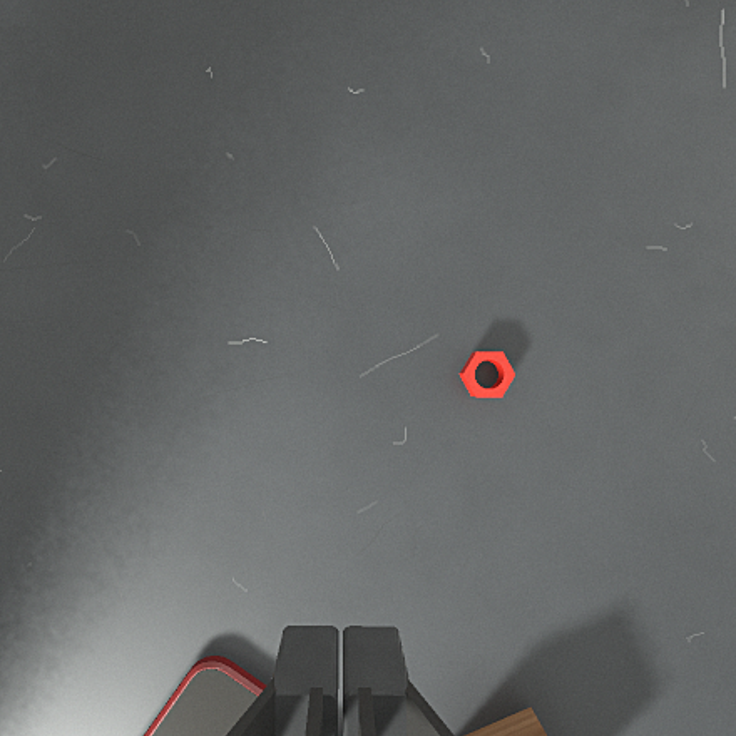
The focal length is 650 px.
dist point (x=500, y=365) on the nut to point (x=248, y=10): 16 cm
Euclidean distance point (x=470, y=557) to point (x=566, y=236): 12 cm
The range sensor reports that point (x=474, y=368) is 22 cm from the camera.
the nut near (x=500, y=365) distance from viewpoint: 22 cm
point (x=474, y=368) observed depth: 22 cm
